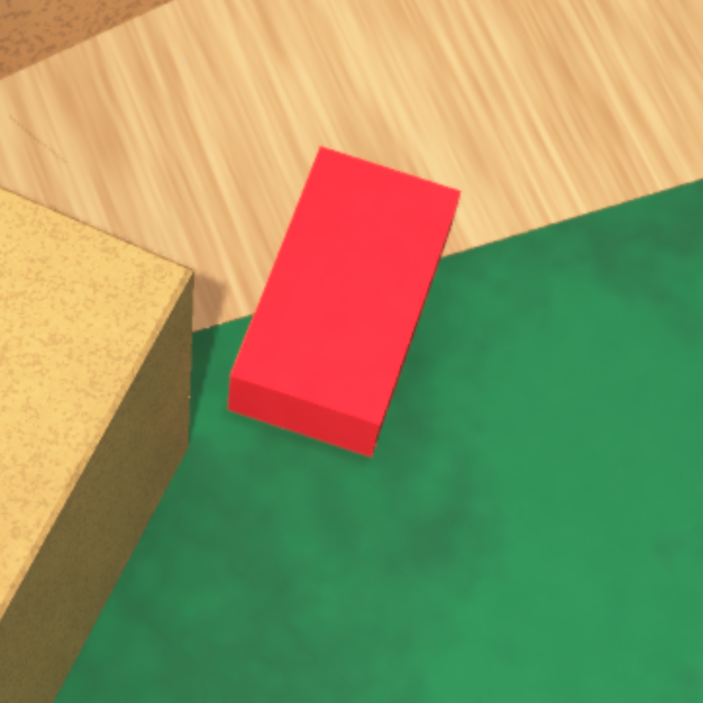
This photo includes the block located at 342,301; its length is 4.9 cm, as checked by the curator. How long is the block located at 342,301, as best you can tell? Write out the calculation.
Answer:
True size ~ 4.9 cm (your figure)
No estimate is needed, so the answer is 4.9 cm.
